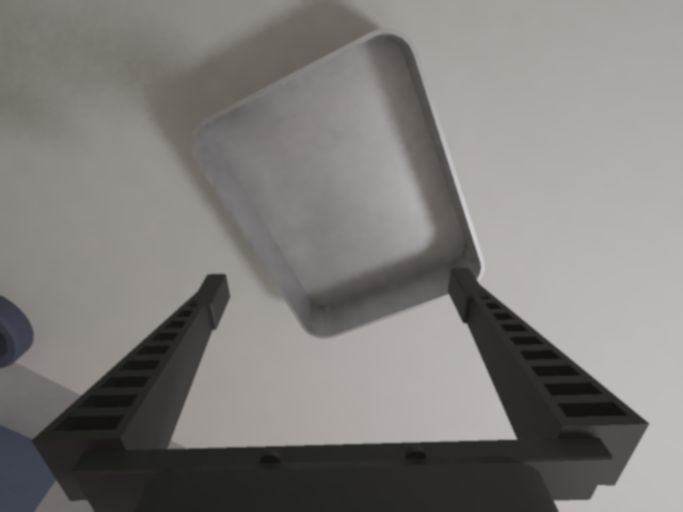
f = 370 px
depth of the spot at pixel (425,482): 7.8 cm
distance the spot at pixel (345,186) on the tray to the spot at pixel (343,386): 22.5 cm
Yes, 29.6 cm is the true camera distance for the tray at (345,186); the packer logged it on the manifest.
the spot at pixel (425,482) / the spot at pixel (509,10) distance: 28.1 cm
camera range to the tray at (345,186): 29.6 cm
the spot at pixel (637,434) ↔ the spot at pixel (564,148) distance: 24.8 cm
